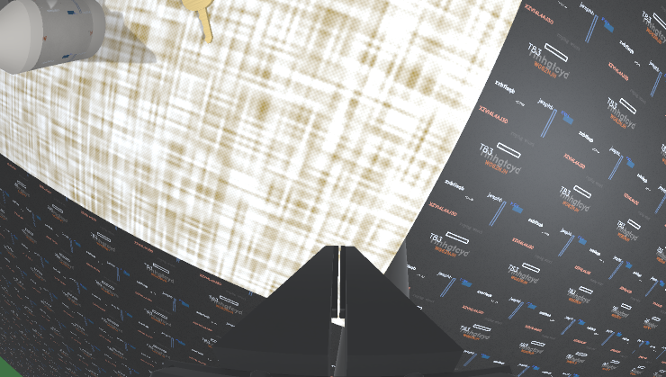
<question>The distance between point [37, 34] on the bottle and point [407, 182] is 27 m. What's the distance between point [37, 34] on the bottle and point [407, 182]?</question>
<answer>I think there's been a mix-up: it looks like 27.3 cm, not 27 m.</answer>
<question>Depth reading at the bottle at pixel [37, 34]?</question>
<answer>14.8 cm</answer>
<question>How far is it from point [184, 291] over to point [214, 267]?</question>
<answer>109.5 cm</answer>
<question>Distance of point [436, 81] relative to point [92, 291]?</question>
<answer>180.4 cm</answer>
